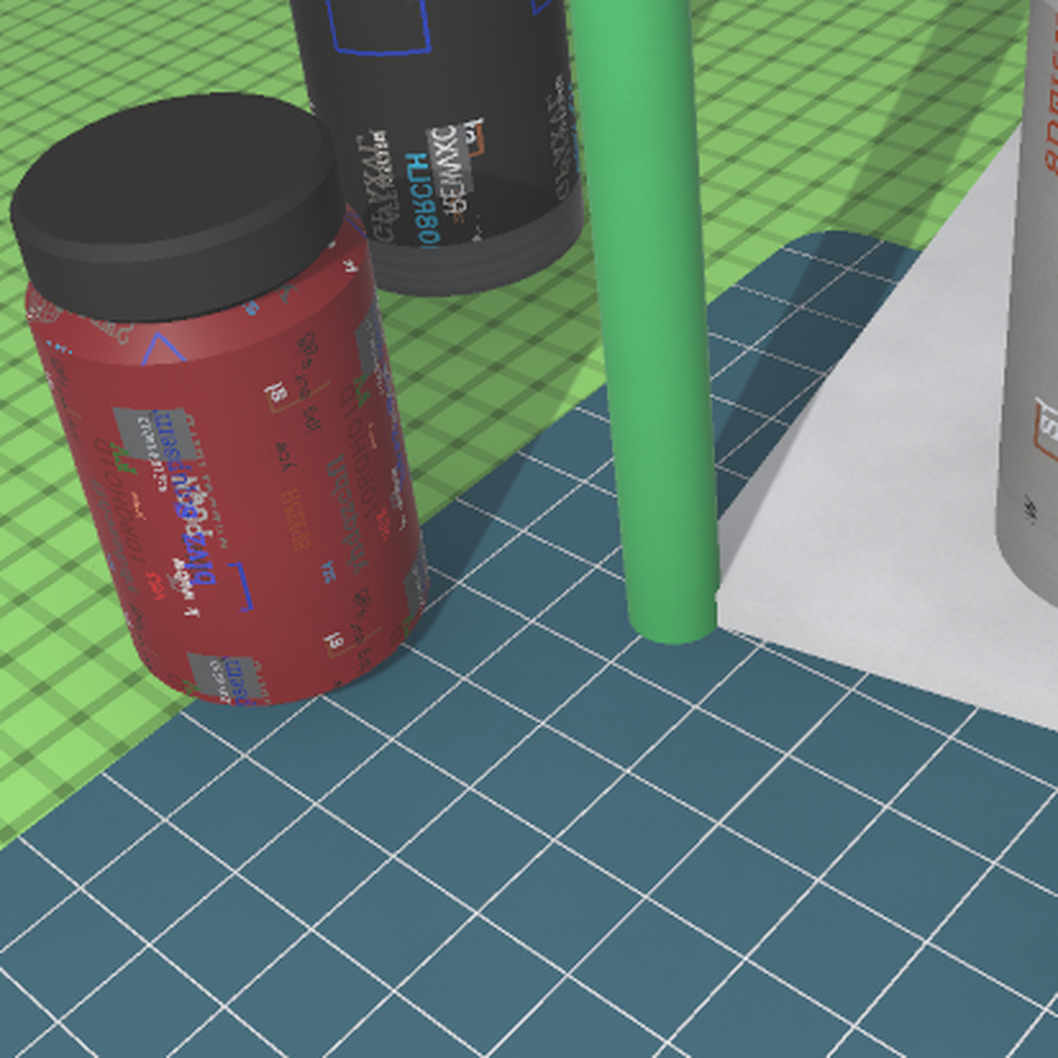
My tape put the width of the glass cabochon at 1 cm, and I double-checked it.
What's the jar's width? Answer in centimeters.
Approx. 5.8 cm.
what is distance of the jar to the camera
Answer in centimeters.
Approx. 29.5 cm.
